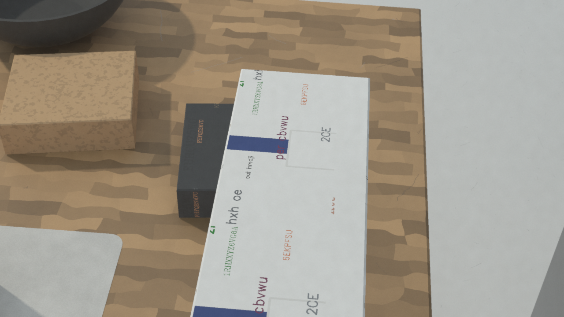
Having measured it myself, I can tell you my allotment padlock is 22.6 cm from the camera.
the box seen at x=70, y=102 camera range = 60.9 cm
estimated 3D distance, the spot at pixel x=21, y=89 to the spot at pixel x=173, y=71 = 12.4 cm
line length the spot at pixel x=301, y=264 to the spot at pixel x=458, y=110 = 168.1 cm
